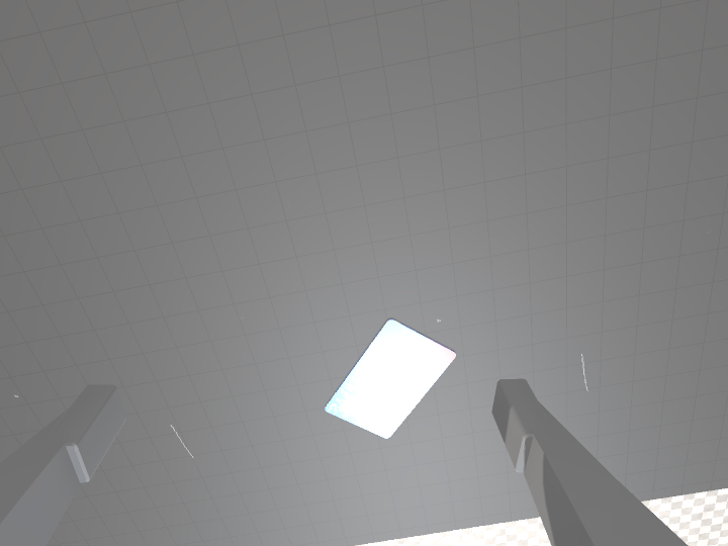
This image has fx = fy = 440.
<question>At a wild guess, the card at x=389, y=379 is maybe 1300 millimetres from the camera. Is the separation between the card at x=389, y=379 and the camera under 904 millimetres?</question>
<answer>yep</answer>
